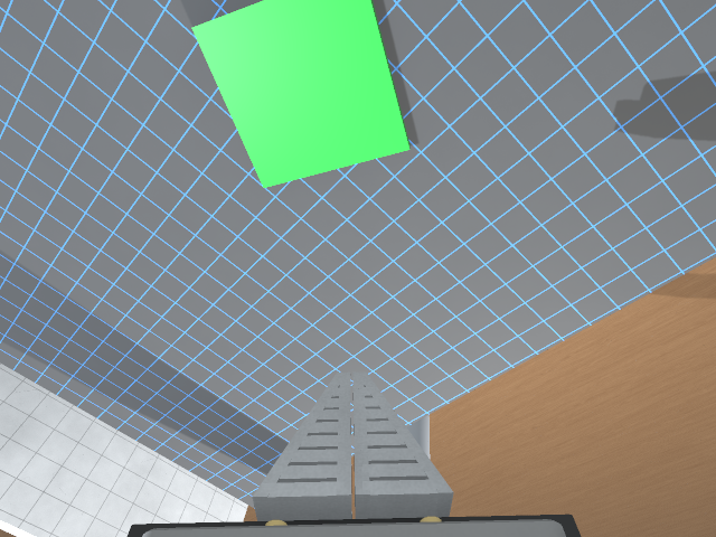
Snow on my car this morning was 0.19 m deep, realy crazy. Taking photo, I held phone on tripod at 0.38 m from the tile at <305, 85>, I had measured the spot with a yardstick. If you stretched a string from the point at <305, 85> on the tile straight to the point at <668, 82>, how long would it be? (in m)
Straight line: 0.283 m.
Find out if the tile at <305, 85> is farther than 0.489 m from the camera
No
